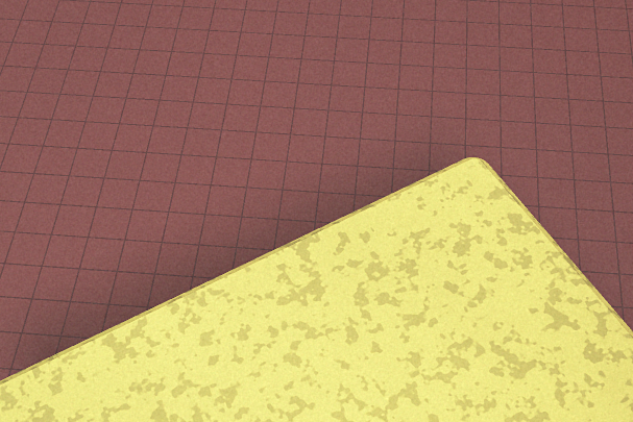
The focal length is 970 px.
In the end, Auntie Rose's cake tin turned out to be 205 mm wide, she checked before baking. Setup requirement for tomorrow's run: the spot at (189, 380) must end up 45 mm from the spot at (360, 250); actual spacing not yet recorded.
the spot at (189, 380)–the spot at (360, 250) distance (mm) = 41
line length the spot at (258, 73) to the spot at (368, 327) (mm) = 112
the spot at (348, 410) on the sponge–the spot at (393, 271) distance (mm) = 29
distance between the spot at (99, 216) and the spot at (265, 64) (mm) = 64
